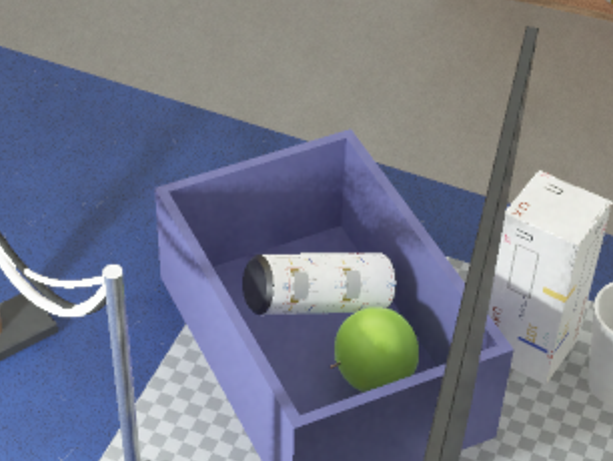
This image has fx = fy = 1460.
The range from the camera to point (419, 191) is 1.51 meters.
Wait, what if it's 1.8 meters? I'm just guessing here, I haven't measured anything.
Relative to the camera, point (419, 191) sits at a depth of 1.51 meters.
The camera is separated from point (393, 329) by 1.27 meters.
